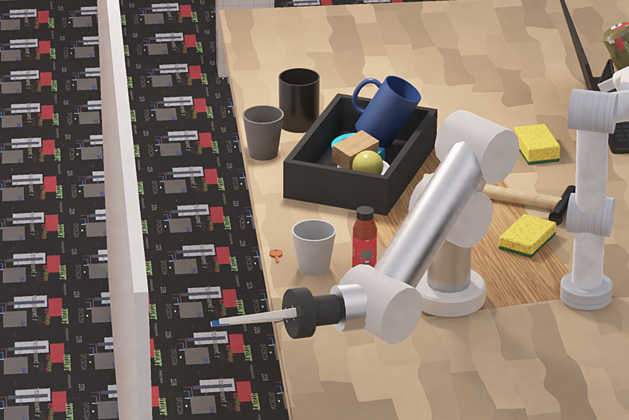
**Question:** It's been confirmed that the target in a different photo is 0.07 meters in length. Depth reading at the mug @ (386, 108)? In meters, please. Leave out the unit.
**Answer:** 4.99

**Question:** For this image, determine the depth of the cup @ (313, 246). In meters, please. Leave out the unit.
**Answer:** 4.63

